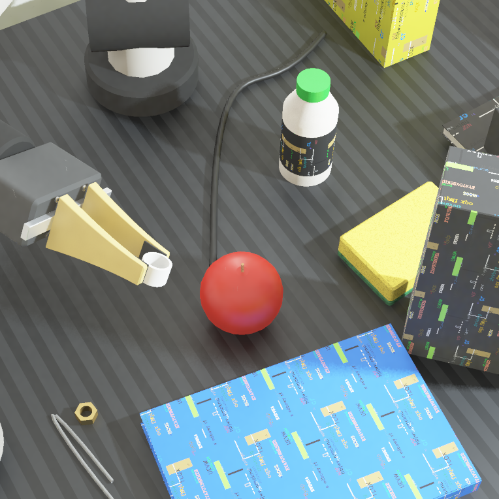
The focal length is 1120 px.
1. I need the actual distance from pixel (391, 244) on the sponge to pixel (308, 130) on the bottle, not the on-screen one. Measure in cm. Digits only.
12.7
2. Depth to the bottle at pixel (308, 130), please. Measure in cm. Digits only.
100.8
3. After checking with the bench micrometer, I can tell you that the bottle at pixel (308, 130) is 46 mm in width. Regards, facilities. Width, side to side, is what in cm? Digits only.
4.6
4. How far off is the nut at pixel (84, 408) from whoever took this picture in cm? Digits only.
84.8
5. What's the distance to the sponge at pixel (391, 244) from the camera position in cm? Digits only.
91.9
